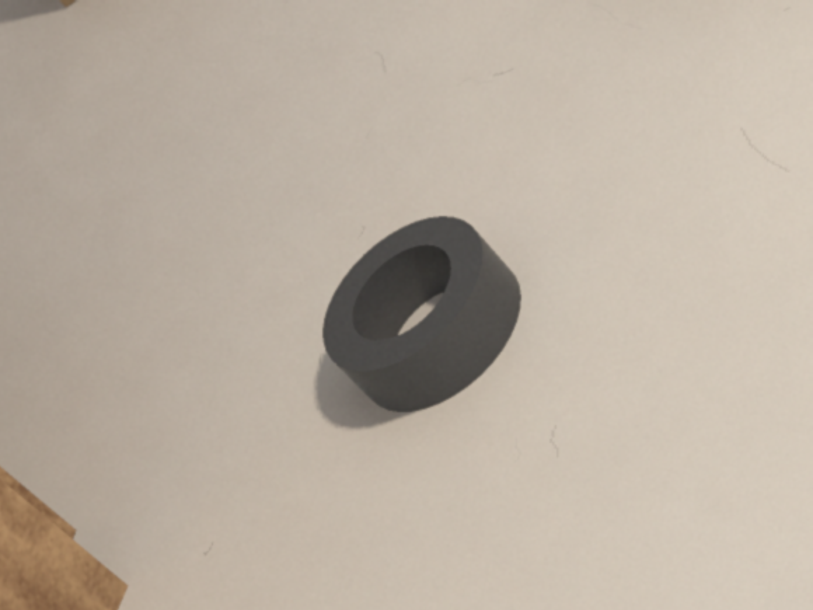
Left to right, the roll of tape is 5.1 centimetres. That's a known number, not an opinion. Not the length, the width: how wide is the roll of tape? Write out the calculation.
Physical span ≈ 5.1 cm (given)
No estimate is needed, so the answer is 5.1 cm.
